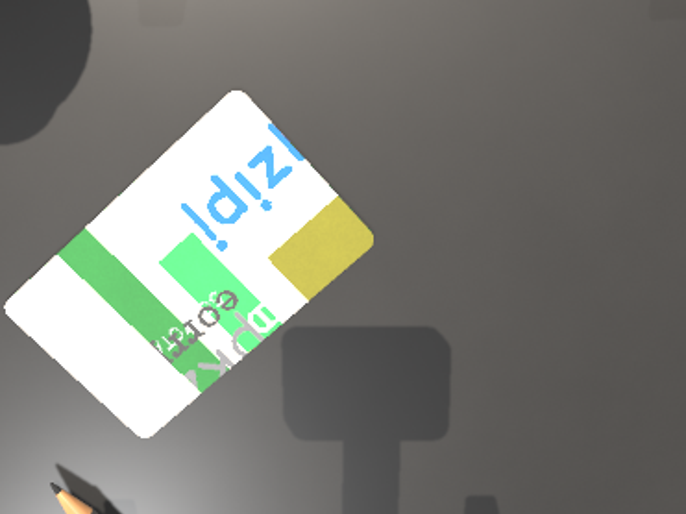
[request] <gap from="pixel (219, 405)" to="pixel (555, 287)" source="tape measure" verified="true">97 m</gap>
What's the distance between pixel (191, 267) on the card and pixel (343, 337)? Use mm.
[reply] About 45 mm apart.
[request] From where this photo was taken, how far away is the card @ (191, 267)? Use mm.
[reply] It's roughly 233 mm from the lens.
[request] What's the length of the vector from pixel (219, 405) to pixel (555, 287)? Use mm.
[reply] Roughly 97 mm. The 97 m figure must have the wrong number or unit.
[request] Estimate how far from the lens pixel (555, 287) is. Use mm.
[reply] It's about 244 mm away.
